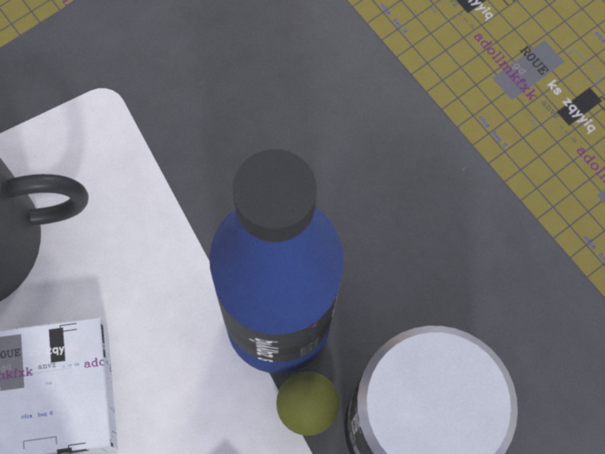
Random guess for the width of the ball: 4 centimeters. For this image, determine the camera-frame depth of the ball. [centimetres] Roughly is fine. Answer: 52
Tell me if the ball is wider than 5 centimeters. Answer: no
